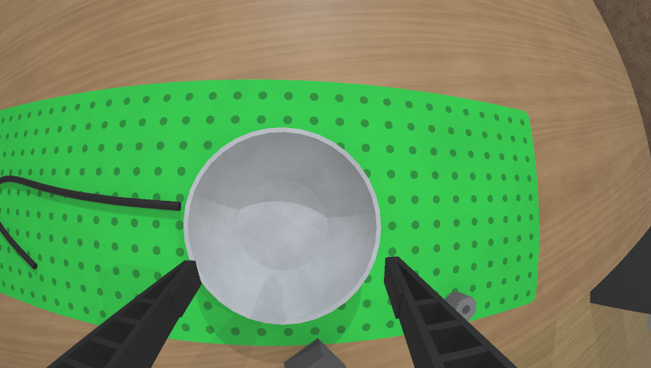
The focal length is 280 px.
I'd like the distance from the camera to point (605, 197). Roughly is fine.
0.27 m

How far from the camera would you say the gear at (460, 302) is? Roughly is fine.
0.19 m

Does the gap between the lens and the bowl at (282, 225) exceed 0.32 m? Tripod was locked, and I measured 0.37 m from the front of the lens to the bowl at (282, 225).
yes

